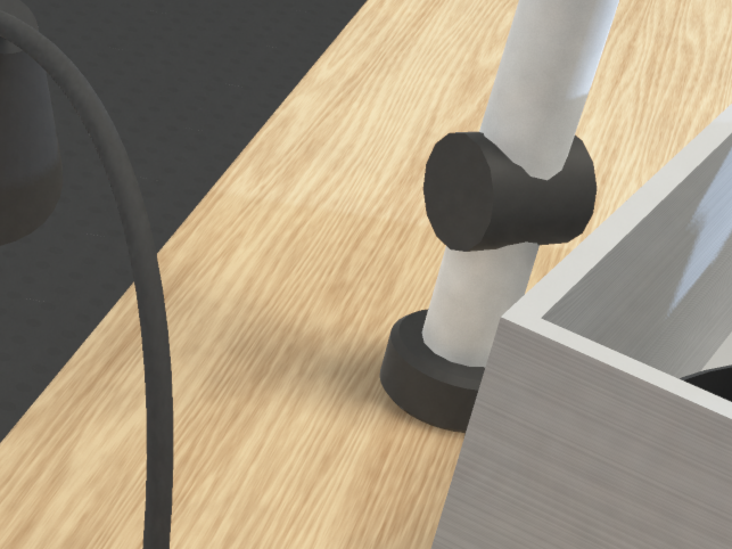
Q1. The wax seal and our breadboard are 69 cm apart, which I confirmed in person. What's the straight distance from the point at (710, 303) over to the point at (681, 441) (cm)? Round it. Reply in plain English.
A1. approx 41 cm

